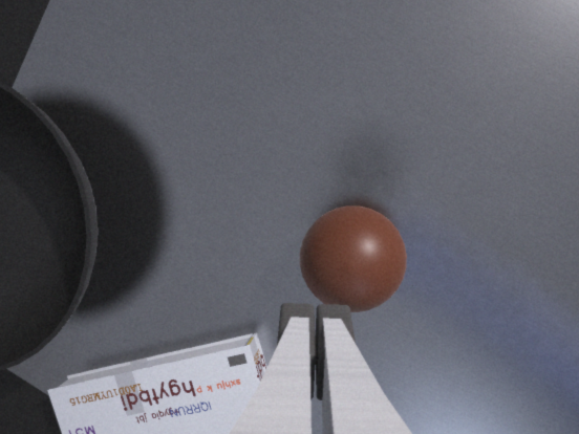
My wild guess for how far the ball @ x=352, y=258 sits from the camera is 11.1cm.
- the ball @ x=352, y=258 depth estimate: 25.5cm.
